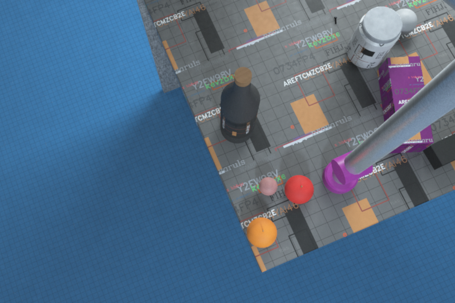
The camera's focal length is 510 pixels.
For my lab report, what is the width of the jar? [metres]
0.086 meters
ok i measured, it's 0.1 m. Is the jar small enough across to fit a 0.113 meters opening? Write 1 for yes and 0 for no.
1
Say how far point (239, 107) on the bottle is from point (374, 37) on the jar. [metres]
0.403 meters
